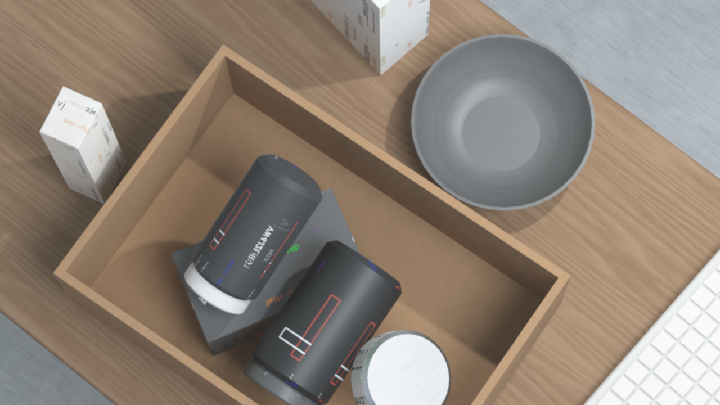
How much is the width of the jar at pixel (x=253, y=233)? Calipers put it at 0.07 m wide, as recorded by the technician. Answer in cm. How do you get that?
Actual size = 7.0 cm, as given
Answer: 7.0 cm
